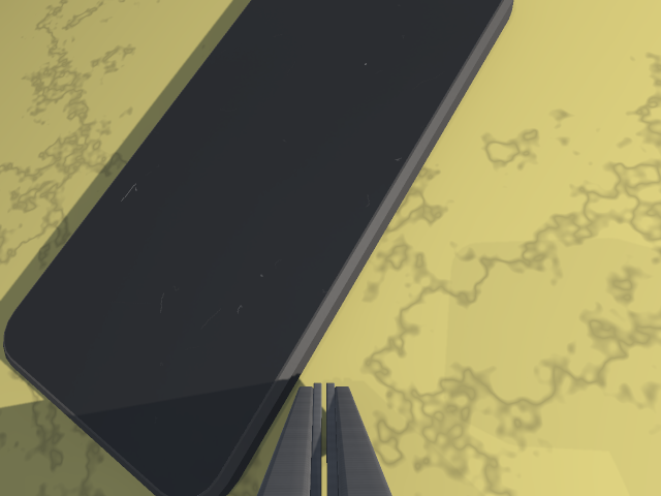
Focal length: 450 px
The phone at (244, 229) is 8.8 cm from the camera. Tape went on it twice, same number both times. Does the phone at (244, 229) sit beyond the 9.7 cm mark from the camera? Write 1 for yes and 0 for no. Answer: 0
